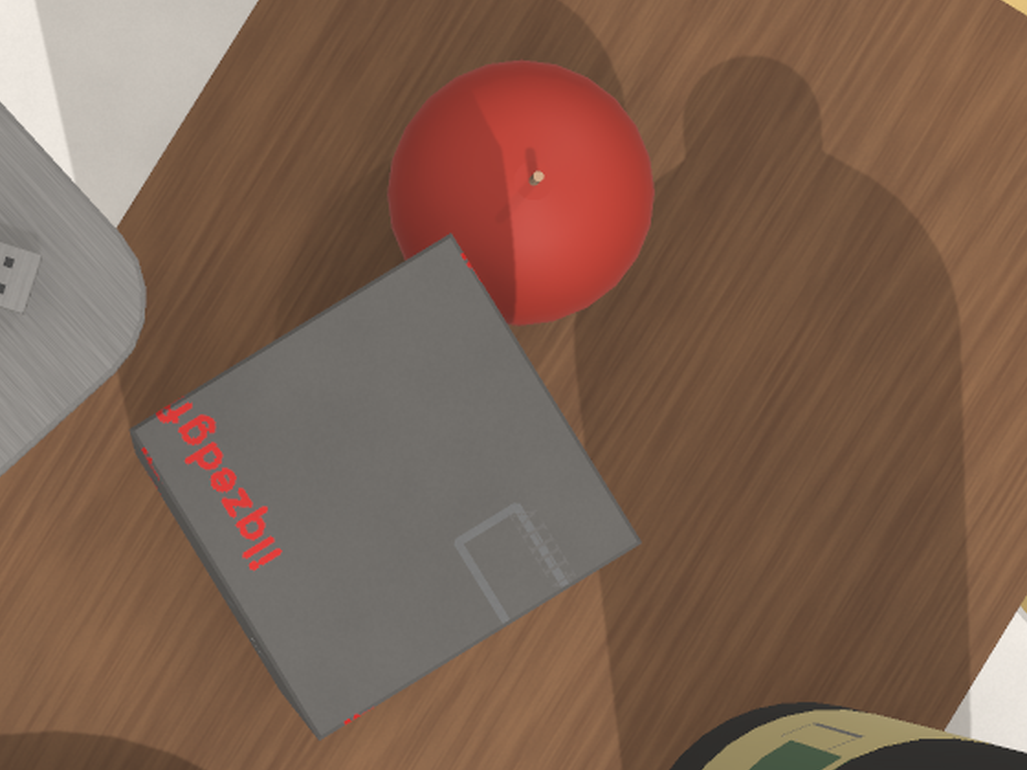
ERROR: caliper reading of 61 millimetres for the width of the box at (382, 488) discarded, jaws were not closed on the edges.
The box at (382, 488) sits 672 millimetres from the camera.
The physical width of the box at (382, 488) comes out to 76 millimetres.
